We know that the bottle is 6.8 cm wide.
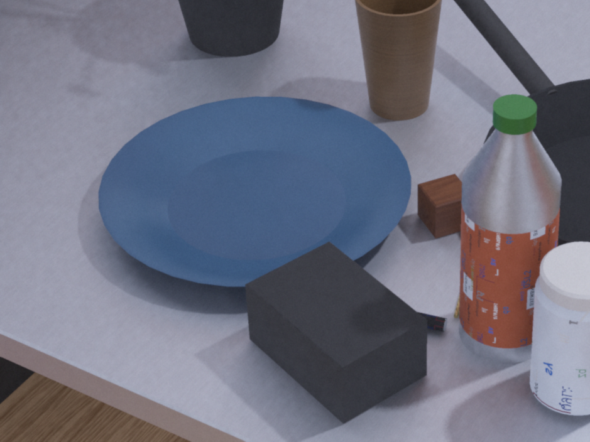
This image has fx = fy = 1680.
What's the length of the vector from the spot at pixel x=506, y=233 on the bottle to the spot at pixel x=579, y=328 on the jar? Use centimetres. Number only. 8.4
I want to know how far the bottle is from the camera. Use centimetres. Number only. 116.5
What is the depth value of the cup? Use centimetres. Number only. 142.2
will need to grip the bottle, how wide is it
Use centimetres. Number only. 6.8
